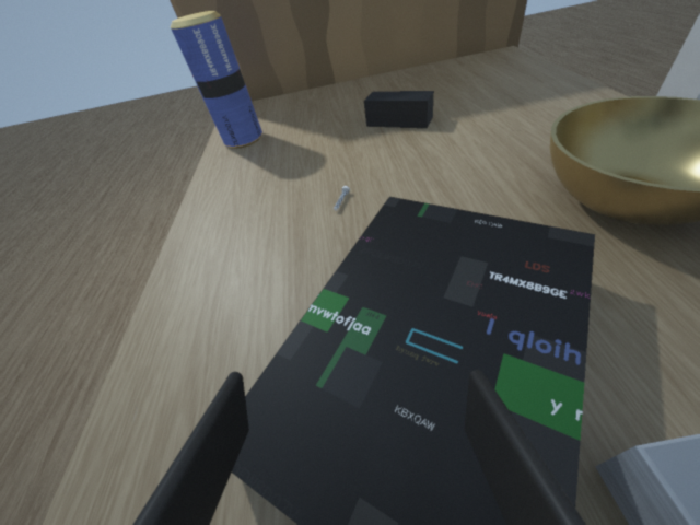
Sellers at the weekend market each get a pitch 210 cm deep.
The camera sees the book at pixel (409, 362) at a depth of 13.9 cm.
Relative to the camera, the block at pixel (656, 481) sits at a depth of 10 cm.
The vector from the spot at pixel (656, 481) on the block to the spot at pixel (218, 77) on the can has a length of 44 cm.
